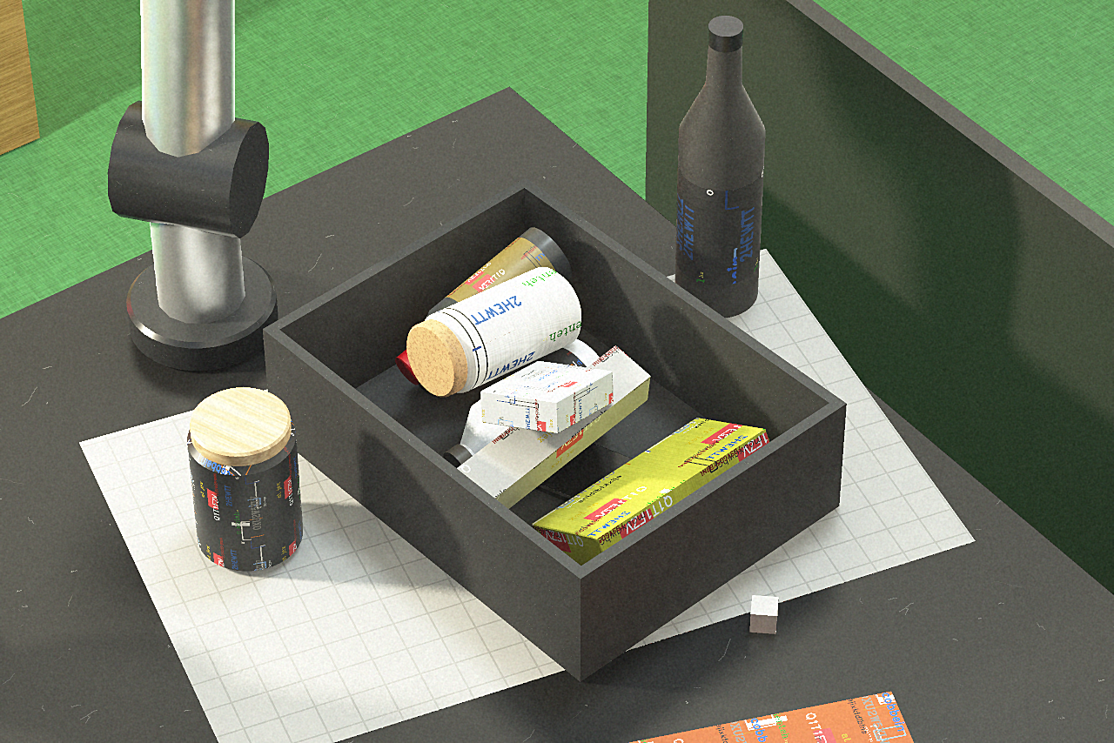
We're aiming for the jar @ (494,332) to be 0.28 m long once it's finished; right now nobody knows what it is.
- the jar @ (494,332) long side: 0.15 m
